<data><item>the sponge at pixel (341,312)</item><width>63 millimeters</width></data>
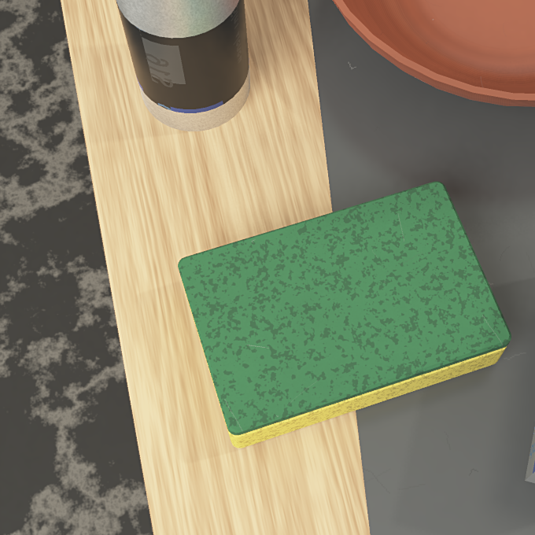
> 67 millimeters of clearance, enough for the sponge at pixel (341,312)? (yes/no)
Yes.
